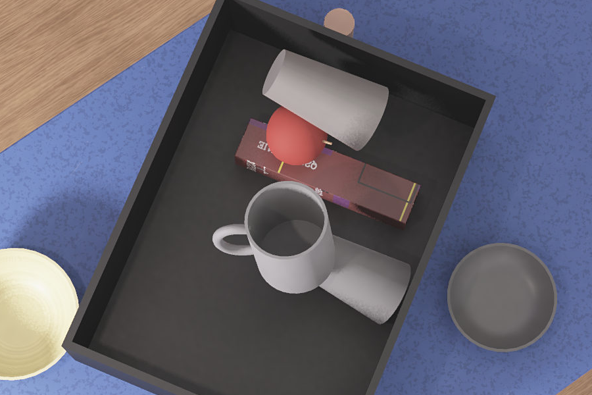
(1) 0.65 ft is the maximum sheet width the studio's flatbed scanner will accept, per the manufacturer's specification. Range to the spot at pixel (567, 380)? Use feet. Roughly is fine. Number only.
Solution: 6
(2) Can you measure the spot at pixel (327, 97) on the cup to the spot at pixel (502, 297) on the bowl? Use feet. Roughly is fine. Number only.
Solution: 1
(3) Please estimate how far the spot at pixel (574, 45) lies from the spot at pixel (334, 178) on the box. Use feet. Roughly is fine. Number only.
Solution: 1
